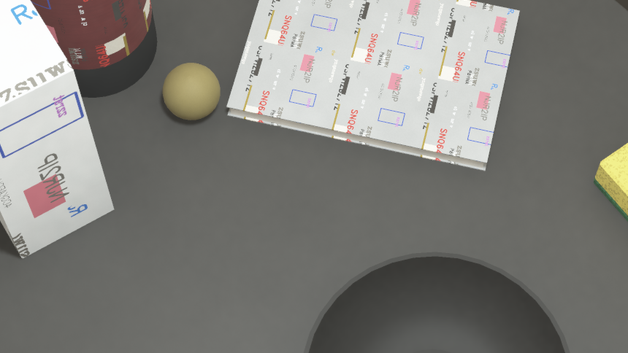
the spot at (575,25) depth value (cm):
110.5
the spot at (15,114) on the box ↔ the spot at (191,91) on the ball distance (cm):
18.8
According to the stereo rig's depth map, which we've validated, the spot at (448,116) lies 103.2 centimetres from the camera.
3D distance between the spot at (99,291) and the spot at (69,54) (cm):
15.6
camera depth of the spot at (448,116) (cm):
103.2
